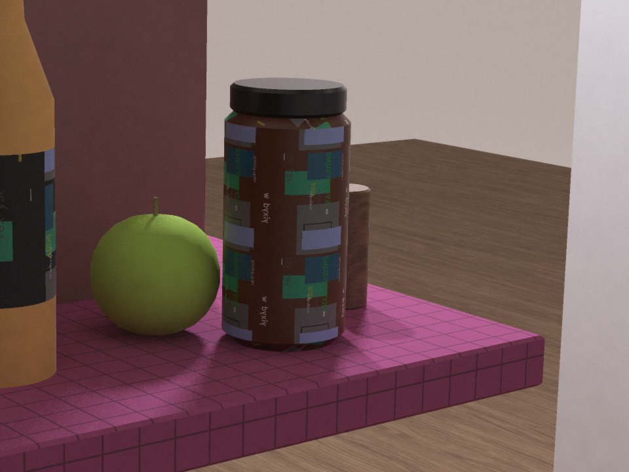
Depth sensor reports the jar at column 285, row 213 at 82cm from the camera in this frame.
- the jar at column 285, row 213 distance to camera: 82cm.
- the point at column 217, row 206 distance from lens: 555cm.
